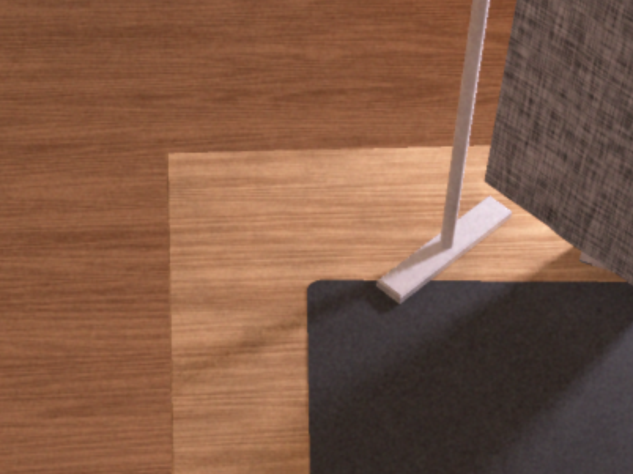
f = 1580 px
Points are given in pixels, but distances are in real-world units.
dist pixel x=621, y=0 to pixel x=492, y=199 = 423mm
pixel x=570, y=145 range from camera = 1276mm
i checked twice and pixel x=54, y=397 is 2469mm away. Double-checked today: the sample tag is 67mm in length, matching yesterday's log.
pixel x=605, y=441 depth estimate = 1375mm
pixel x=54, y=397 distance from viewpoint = 2469mm
